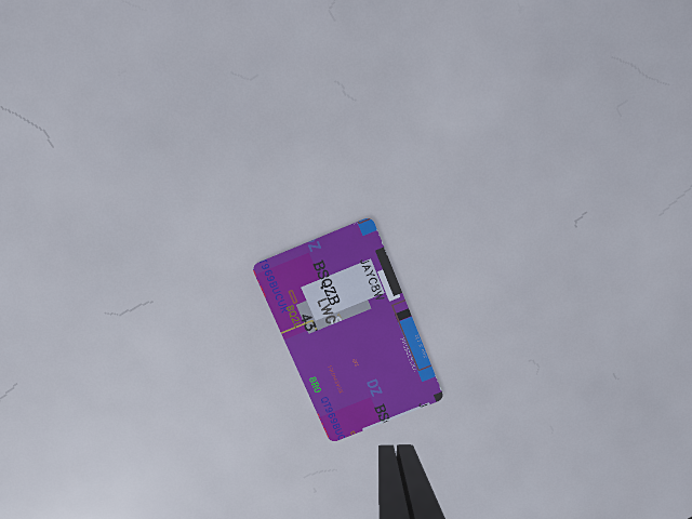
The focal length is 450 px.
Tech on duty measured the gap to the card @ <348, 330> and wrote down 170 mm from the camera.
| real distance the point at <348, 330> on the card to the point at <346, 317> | 5 mm |
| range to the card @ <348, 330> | 170 mm |
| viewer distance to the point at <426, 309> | 170 mm |
